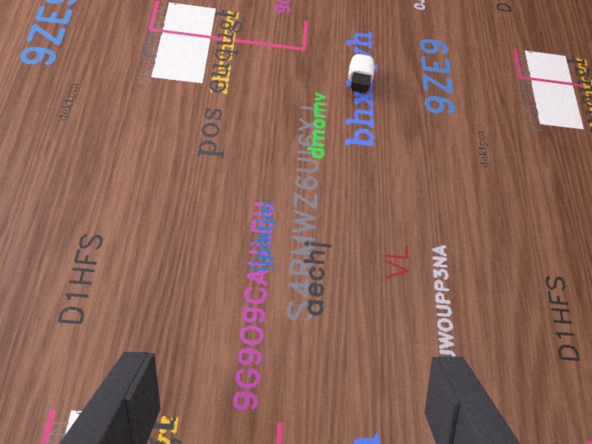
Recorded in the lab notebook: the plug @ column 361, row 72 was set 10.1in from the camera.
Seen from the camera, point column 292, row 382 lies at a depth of 7.6in.
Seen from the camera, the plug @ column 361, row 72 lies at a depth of 10.1in.
